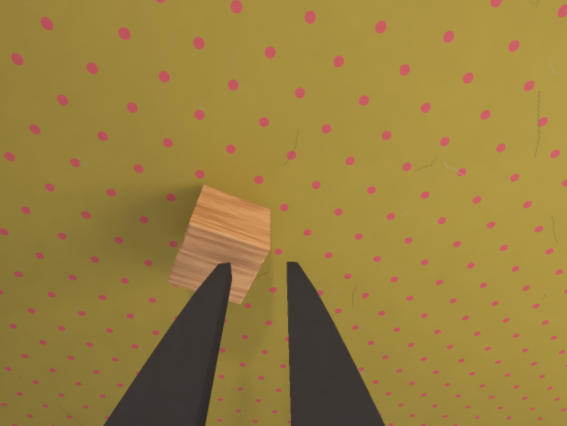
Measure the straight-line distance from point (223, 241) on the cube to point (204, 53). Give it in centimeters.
8.2
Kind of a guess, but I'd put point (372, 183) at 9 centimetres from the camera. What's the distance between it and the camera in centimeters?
18.1
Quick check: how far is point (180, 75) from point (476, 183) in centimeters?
16.2
